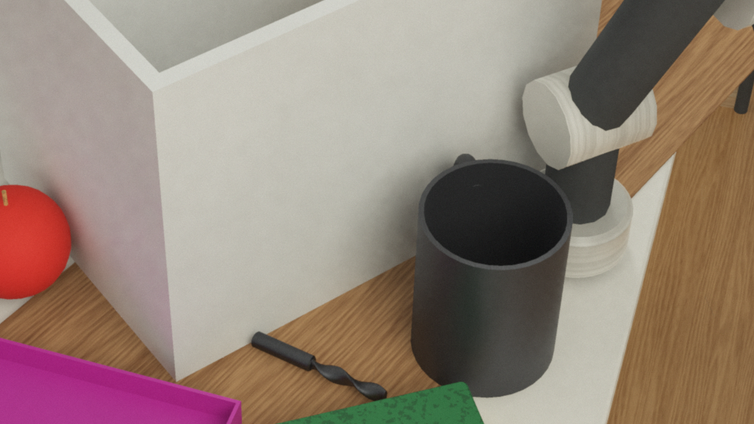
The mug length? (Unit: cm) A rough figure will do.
Roughly 13 centimeters
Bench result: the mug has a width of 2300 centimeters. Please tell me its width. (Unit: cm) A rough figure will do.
About 8 centimeters, going by the photo. Is 2300 centimeters a typo?
